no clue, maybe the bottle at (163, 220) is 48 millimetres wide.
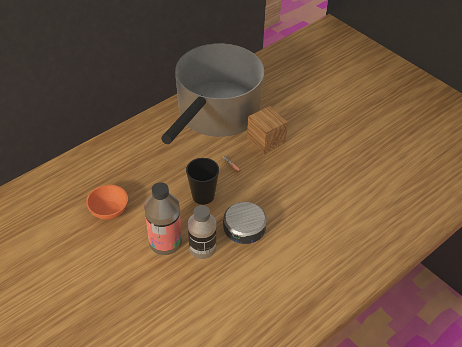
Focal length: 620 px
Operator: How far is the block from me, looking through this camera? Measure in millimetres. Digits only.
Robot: 1345
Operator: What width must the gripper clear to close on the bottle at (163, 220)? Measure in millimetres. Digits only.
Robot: 61
